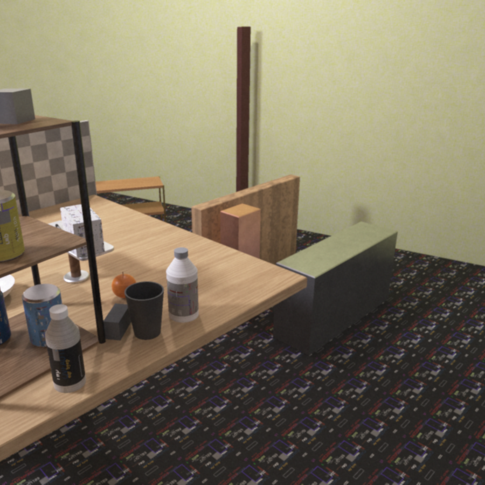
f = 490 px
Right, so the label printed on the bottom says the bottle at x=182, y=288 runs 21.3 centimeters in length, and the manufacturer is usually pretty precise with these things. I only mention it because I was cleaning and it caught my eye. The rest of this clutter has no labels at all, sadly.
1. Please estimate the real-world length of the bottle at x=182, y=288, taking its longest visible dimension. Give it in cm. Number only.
21.3
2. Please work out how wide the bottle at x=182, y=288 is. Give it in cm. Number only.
8.3
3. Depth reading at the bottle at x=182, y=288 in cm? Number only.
134.7
